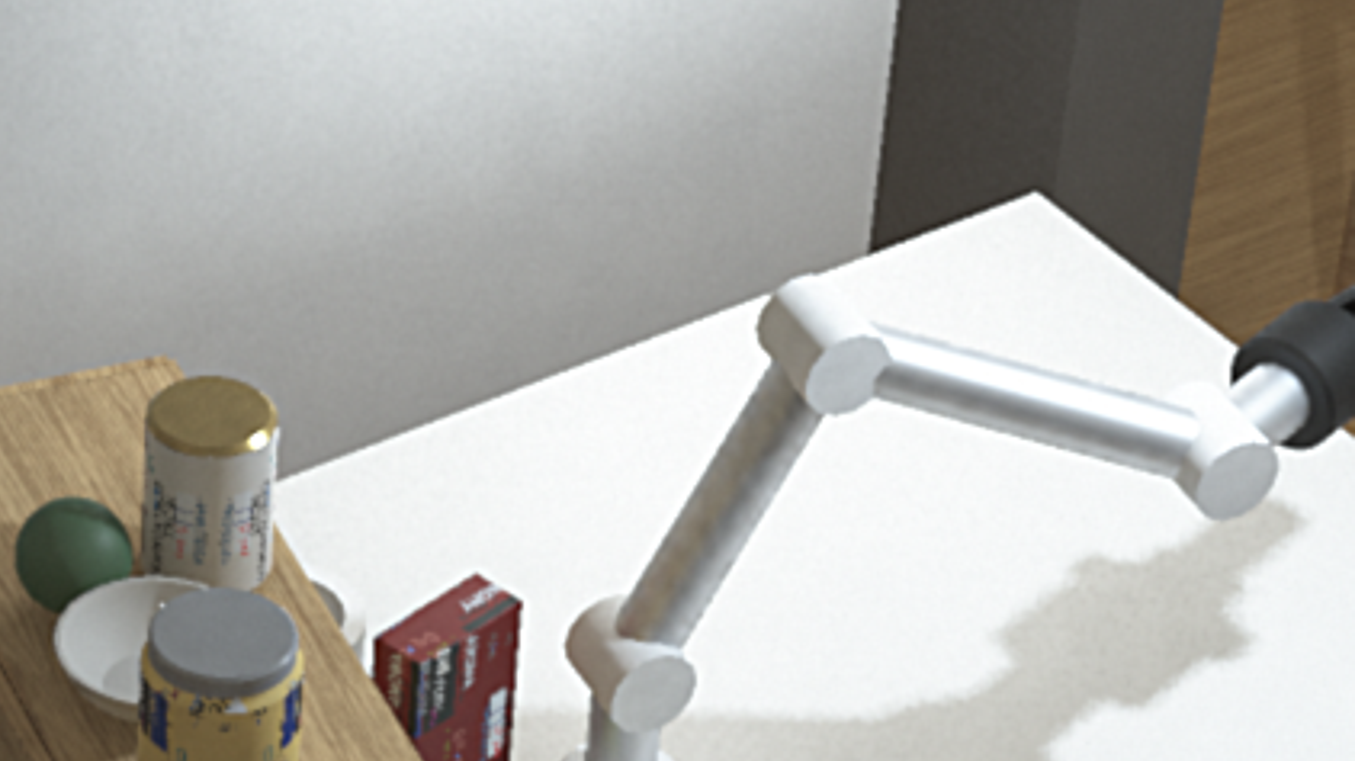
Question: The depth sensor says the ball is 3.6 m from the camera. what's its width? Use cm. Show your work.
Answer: Distance ≈ 360.0 cm (given)
Opposite edges: (17, 577), (120, 523)
Apparent span = √((120 − 17)² + (577 − 523)²) = 116 px
Focal length ≈ 6490 px
True span = distance × apparent span / focal length = 360.0 × 116 / 6490 = 6.4 cm
